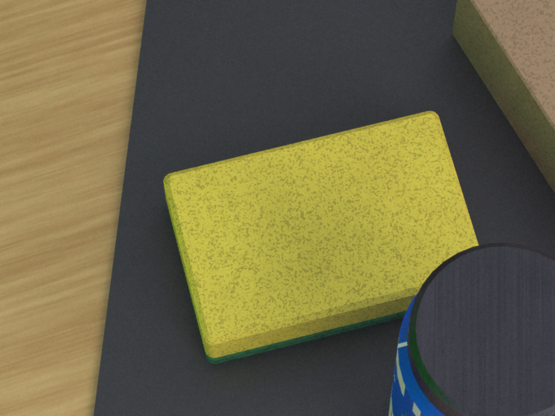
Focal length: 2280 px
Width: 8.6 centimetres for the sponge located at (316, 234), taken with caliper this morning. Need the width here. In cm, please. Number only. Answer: 8.6
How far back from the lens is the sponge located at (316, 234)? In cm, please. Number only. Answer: 99
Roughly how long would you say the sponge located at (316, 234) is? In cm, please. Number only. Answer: 12.6
